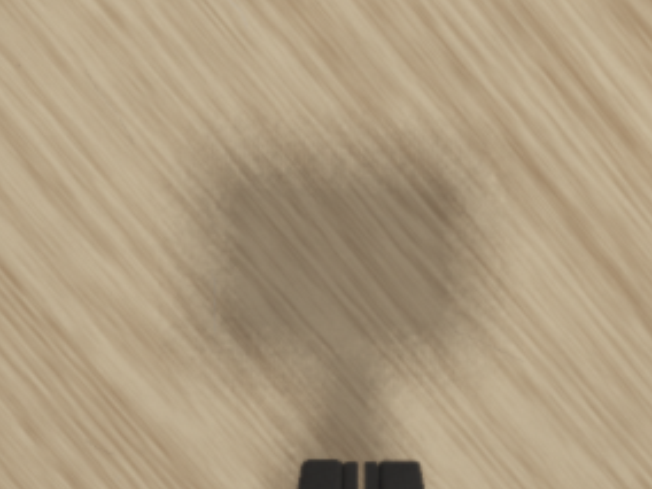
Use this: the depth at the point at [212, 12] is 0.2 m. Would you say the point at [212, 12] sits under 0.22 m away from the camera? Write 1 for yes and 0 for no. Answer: 1
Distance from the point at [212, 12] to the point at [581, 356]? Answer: 0.1 m
